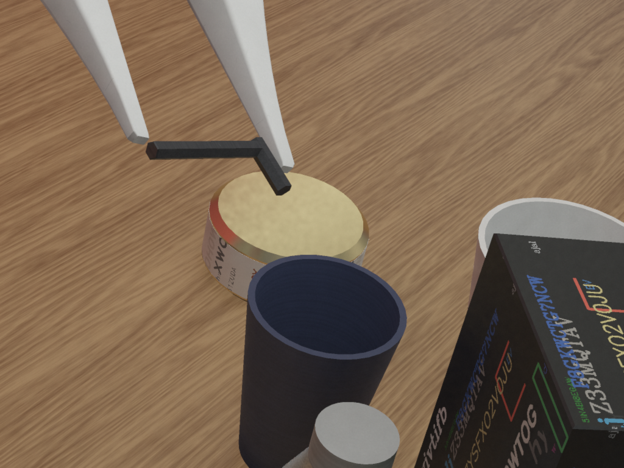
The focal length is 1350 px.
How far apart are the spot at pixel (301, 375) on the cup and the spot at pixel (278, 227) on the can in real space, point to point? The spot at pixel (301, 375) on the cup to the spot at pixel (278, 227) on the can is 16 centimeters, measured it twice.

The spot at pixel (301, 375) on the cup and the spot at pixel (278, 227) on the can are 16 centimeters apart.

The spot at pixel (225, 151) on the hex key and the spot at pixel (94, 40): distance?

The distance from the spot at pixel (225, 151) on the hex key to the spot at pixel (94, 40) is 5 centimeters.

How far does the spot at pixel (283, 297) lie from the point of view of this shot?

The depth of the spot at pixel (283, 297) is 60 centimeters.

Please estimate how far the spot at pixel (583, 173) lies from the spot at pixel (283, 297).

The segment joining the spot at pixel (583, 173) and the spot at pixel (283, 297) has a length of 34 centimeters.

